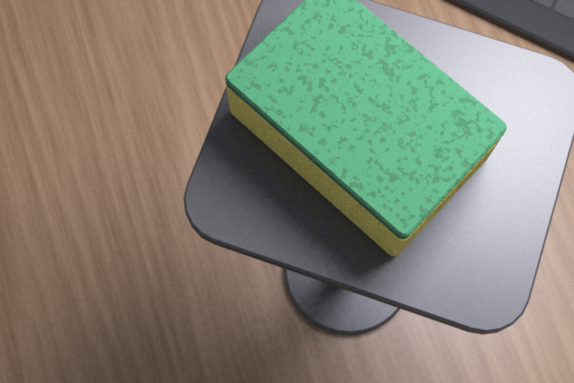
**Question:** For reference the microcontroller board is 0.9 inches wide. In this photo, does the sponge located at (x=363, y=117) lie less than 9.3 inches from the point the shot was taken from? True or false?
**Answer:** false

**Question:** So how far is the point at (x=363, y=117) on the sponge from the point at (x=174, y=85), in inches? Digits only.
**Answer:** 14

